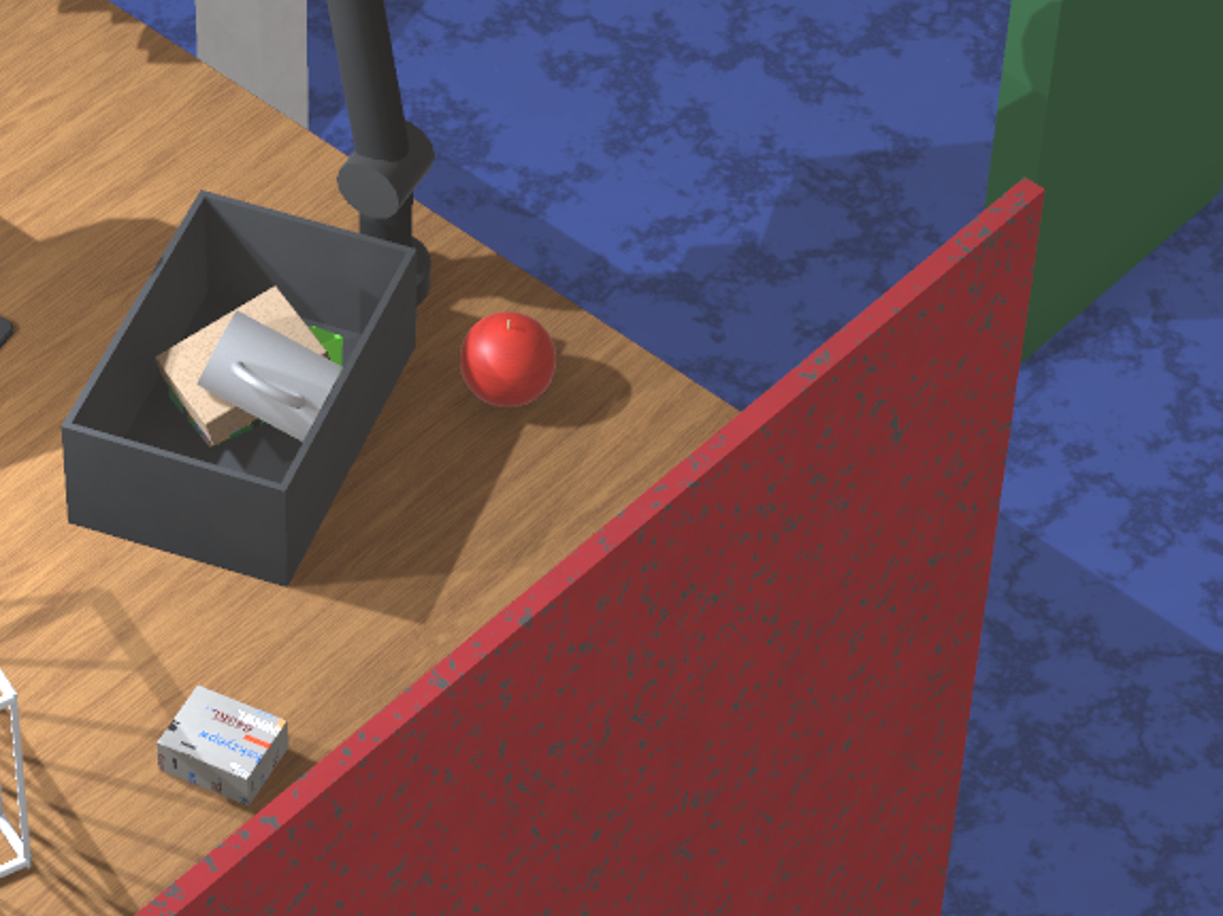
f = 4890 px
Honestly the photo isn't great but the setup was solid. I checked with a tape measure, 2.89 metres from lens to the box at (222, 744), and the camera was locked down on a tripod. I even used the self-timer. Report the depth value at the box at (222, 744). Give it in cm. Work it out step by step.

Depth = 289.0 cm, as given
Answer: 289.0 cm
